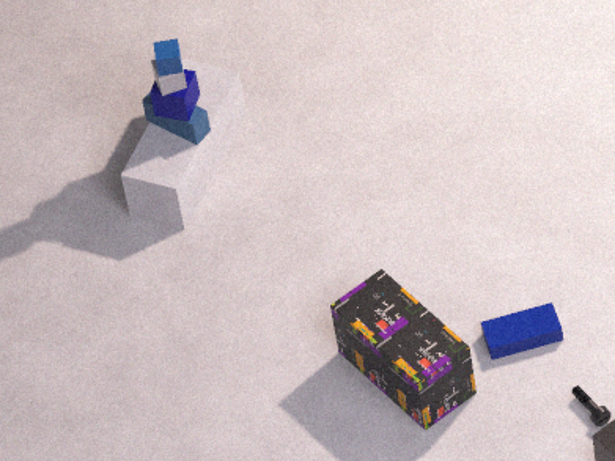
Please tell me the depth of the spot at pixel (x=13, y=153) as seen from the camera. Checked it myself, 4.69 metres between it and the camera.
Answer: 4.69 metres.
